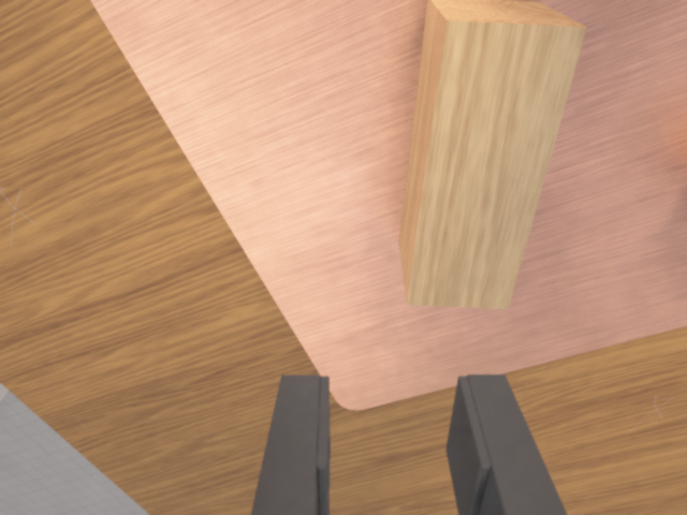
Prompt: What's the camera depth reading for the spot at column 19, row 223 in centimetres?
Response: 33.1cm

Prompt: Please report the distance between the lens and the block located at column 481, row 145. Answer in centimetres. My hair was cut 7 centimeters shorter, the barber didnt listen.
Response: 23cm

